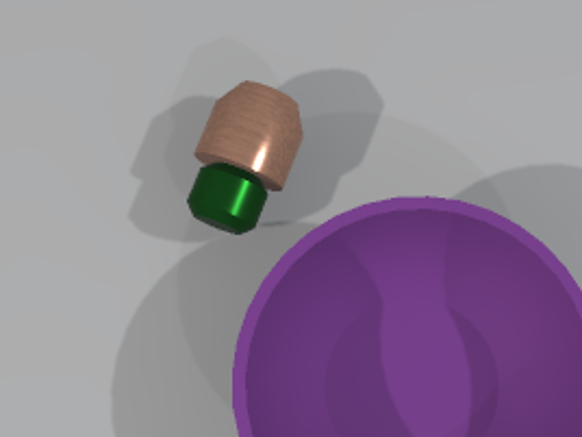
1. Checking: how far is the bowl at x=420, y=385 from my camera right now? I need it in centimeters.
Estimated at 29.6 cm.
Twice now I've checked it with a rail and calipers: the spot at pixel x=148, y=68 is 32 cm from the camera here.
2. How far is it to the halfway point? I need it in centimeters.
That comes to 16 cm.
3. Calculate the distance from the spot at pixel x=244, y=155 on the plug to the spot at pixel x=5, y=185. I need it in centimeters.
It comes to 6.5 cm.
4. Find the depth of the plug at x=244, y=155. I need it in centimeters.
Depth: 29.2 cm.
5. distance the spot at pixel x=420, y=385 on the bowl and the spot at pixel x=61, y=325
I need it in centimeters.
Straight line: 9.1 cm.
